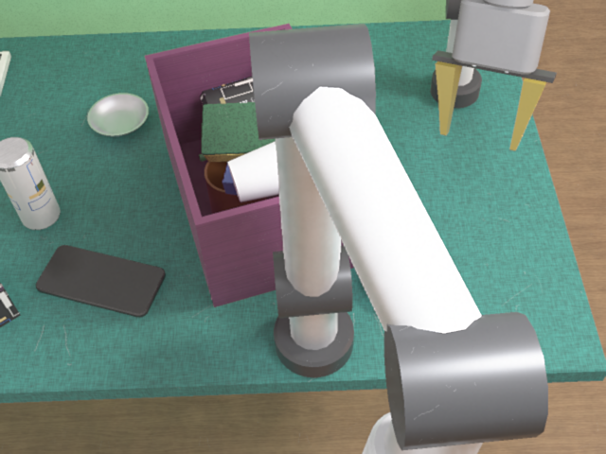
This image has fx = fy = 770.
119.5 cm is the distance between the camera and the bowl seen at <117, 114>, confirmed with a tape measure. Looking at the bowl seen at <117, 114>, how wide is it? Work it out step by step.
Distance = 119.5 cm (as stated)
Endpoints: (88, 118), (147, 111)
Apparent size = √((147 - 88)² + (118 - 111)²) = 59 px
Real size = distance × apparent size / focal length = 119.5 × 59 / 770 = 9.2 cm
